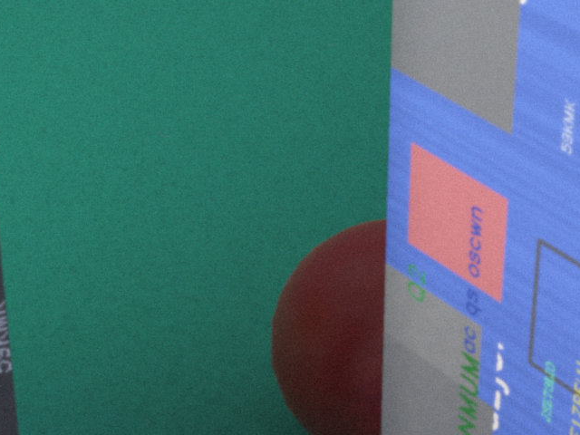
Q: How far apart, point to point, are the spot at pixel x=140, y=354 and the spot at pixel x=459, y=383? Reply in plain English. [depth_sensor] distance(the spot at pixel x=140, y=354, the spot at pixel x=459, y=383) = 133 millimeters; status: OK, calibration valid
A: A straight line from the spot at pixel x=140, y=354 to the spot at pixel x=459, y=383 would be 133 millimeters long.
